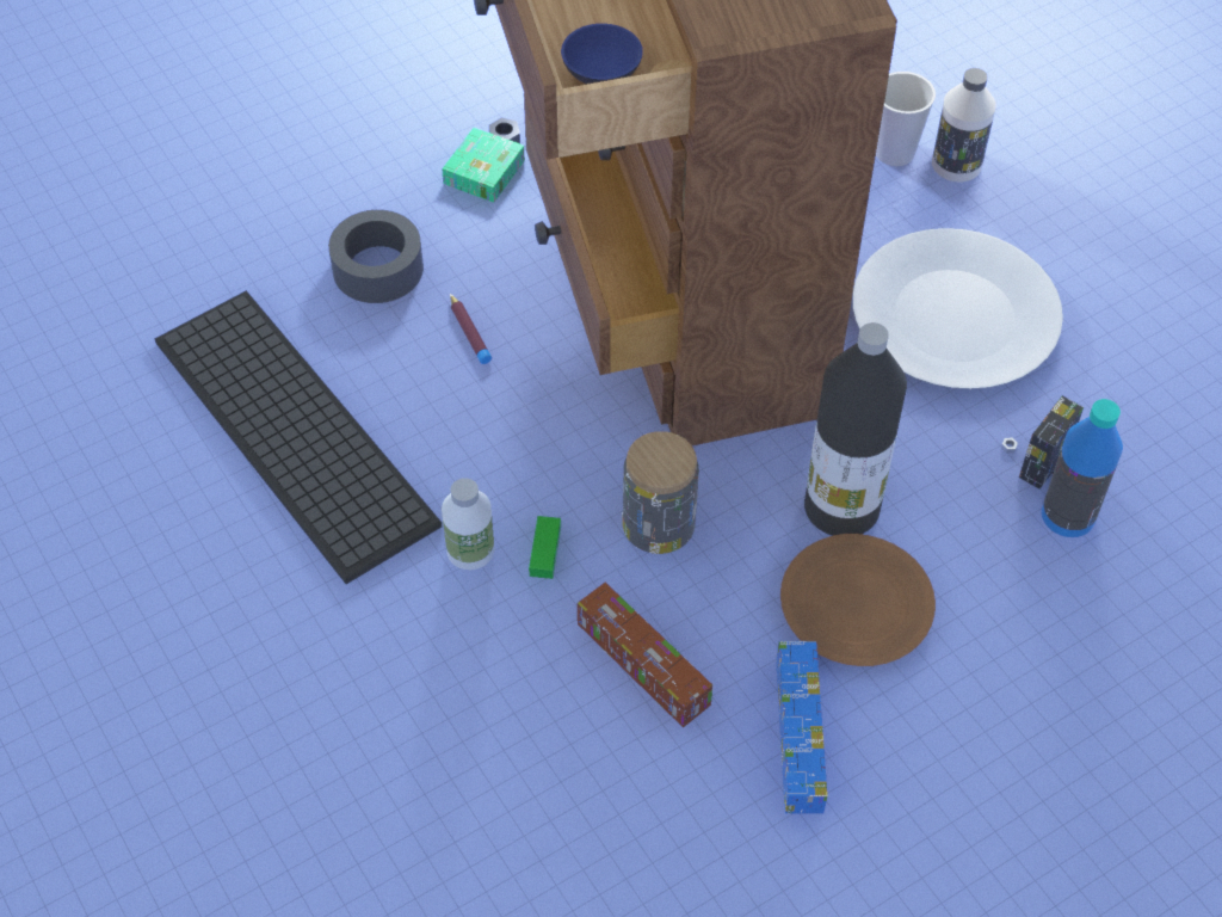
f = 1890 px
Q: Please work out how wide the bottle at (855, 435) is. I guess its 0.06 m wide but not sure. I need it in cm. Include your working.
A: Depth ≈ 201.3 cm
Endpoints: (816, 423), (895, 435)
Apparent span = √((895 - 816)² + (435 - 423)²) = 80 px
Real span = depth × apparent span / focal length = 201.3 × 80 / 1890 = 8.5 cm
